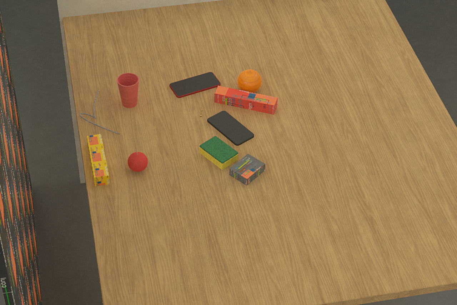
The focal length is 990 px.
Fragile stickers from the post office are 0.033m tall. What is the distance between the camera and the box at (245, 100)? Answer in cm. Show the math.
Physical size ≈ 5.5 cm
Endpoints: (244, 108), (247, 91)
Size in pixels = √((247 - 244)² + (108 - 91)²) = 17 px
Distance = focal length · physical size / size in pixels = 990 · 5.5 / 17 = 320.3 cm
